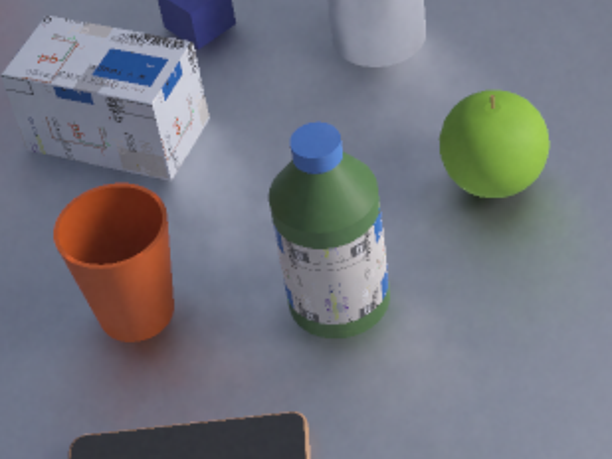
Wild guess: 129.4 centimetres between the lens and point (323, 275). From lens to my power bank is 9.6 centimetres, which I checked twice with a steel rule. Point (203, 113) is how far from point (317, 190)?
24 centimetres

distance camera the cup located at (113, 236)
99.8 centimetres

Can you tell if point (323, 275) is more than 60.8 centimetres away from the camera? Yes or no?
Yes

